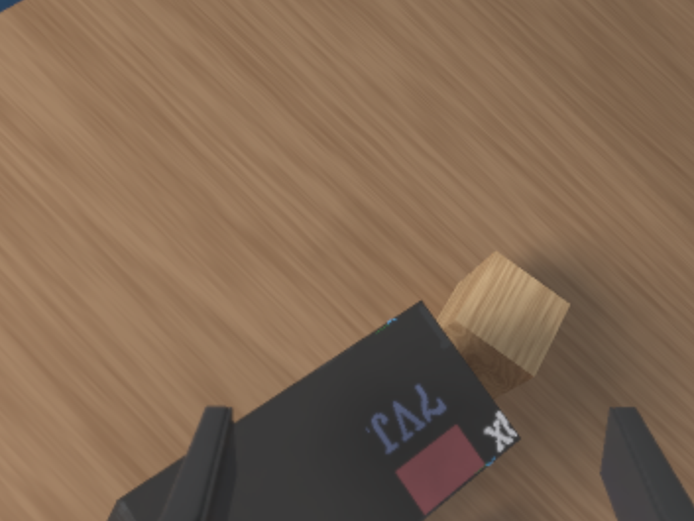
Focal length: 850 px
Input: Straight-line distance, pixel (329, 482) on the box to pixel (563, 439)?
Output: 5.7 inches
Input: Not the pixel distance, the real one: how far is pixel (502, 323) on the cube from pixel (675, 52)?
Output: 8 inches
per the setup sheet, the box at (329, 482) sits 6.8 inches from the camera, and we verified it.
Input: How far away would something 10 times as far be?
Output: 68 inches
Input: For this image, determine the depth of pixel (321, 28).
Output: 12.6 inches
